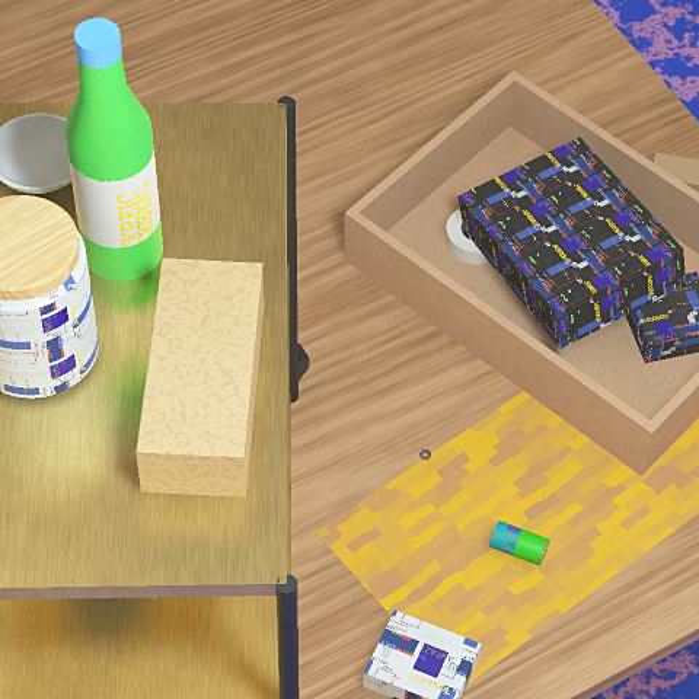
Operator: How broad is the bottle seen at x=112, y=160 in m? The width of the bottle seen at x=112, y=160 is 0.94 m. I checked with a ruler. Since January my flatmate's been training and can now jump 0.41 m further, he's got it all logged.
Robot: Roughly 0.06 m. The 0.94 m figure must have the wrong number or unit.
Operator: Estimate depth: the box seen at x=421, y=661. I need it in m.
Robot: 1.83 m.
